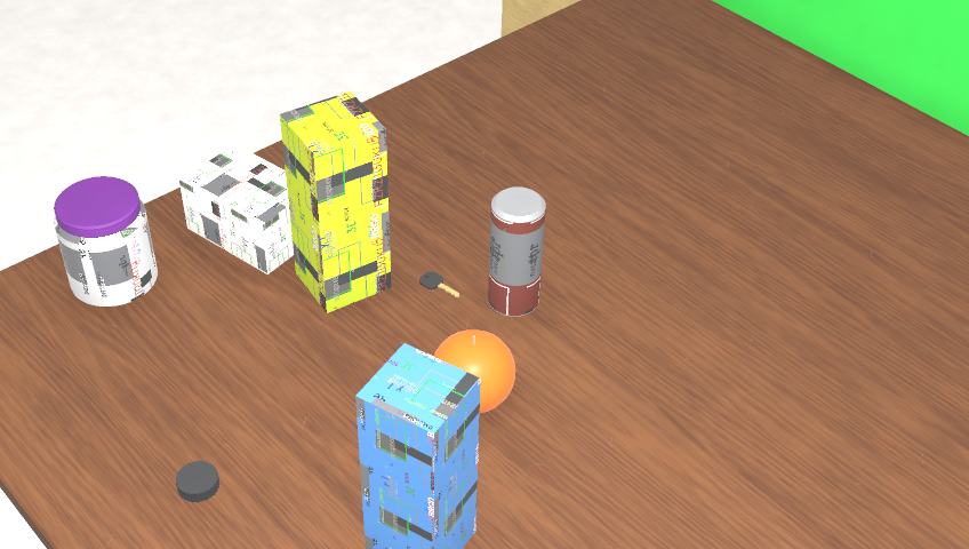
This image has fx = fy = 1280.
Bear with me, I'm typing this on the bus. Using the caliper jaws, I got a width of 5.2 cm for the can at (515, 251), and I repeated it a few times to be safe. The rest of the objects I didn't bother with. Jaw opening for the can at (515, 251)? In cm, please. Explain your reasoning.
Real span ~ 5.2 cm, as given
So the width is 5.2 cm.
